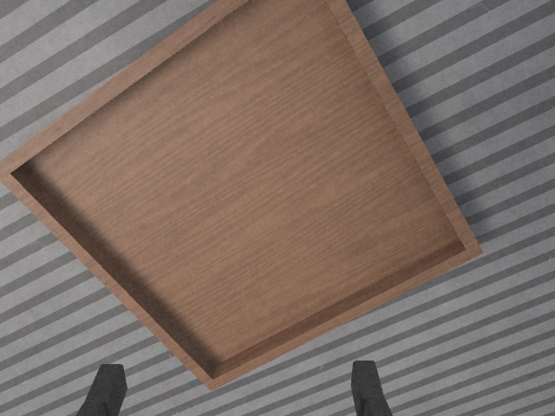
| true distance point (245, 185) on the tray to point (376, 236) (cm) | 7.5 |
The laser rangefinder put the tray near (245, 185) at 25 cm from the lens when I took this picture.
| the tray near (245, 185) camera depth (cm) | 25 |
